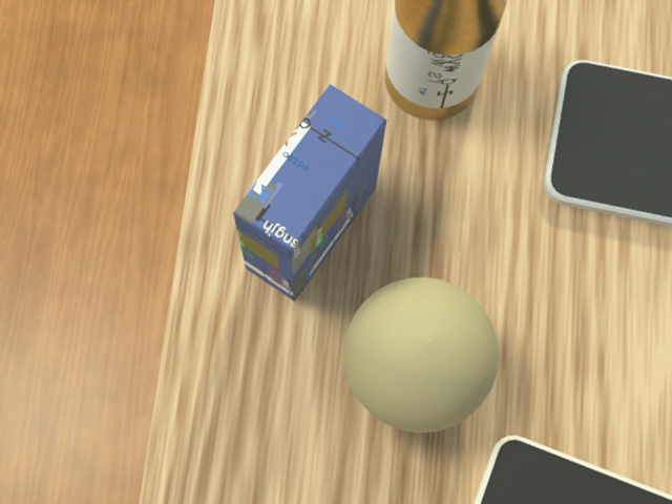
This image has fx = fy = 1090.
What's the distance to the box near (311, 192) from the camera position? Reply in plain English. That's 434 mm.
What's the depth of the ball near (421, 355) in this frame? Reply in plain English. Approximately 436 mm.
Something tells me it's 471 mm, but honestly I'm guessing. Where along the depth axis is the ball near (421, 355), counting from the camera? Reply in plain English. It's about 436 mm away.
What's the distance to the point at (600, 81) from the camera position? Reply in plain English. Maybe 535 mm.
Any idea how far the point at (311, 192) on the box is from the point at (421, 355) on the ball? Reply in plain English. ~79 mm
